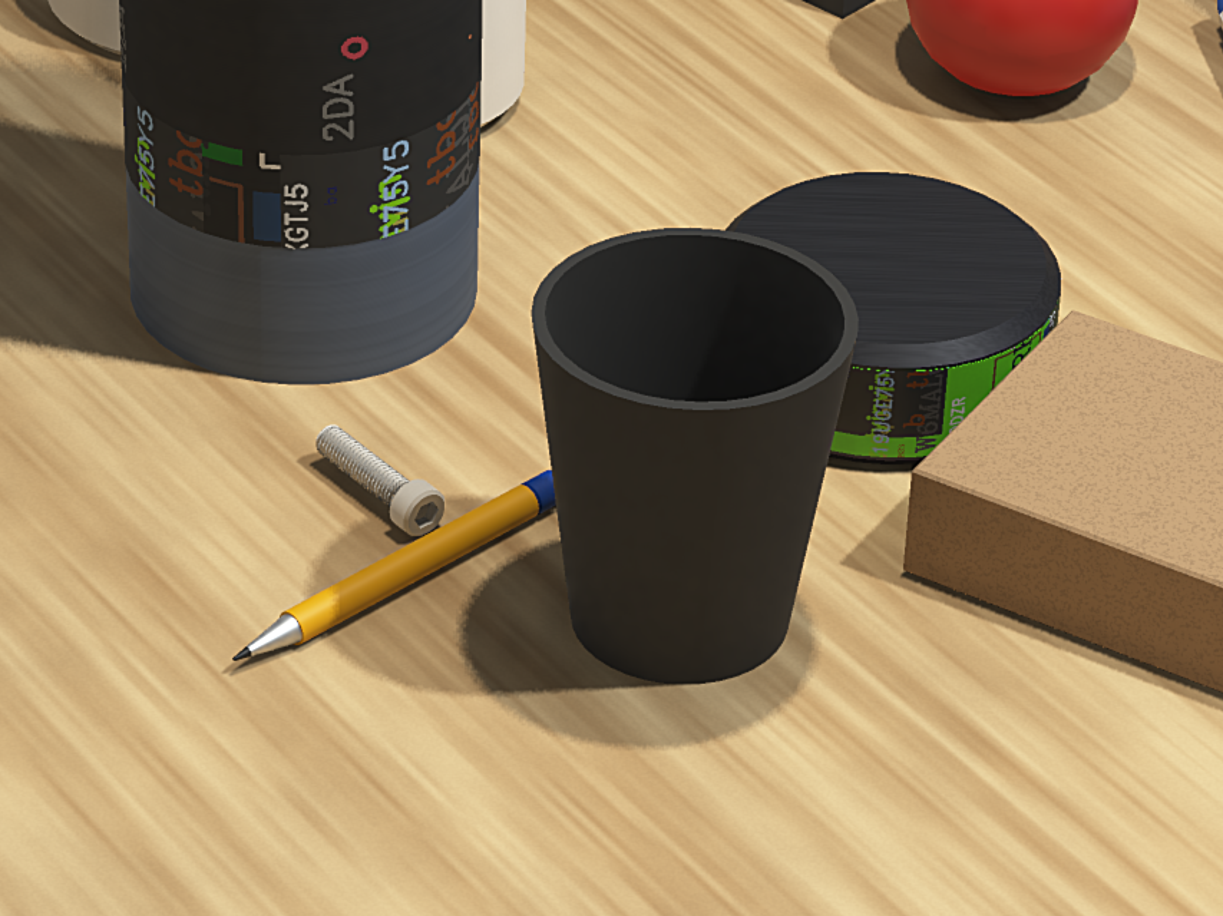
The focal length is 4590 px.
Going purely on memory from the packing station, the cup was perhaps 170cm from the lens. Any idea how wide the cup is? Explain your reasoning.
Depth ≈ 100.8 cm
Edges: (553, 472), (831, 436)
Span in pixels = √((831 − 553)² + (472 − 436)²) = 280 px
True span = depth × span in pixels / focal length = 100.8 × 280 / 4590 = 6.1 cm
